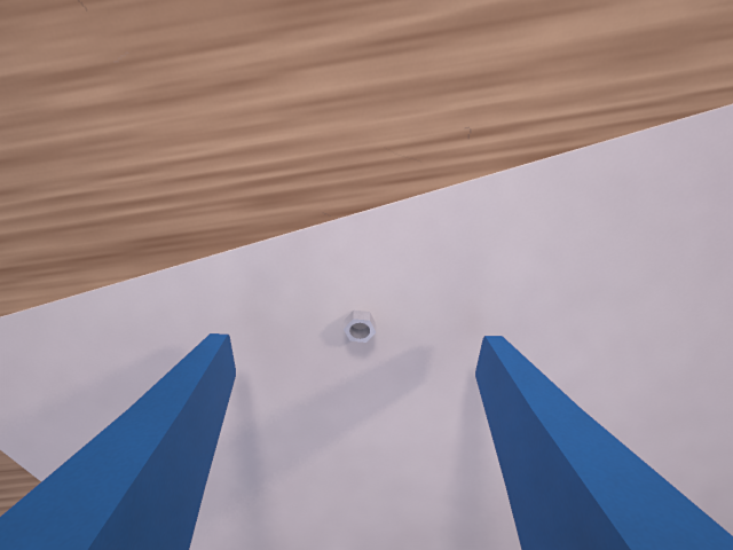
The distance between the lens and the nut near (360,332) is 13.7 centimeters.
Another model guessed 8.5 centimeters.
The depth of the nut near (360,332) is 13.7 centimeters.
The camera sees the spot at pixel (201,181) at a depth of 11.2 centimeters.
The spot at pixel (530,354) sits 14.5 centimeters from the camera.
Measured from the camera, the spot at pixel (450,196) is 11.4 centimeters away.
